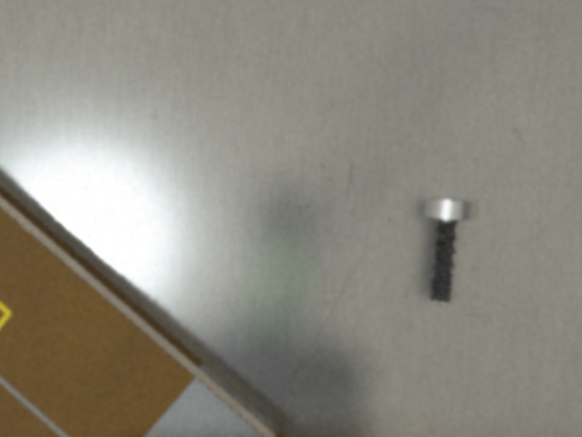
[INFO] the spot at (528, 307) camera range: 18.1 cm.
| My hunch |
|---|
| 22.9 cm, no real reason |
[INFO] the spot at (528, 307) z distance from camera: 18.1 cm.
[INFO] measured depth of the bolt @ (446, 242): 17.3 cm.
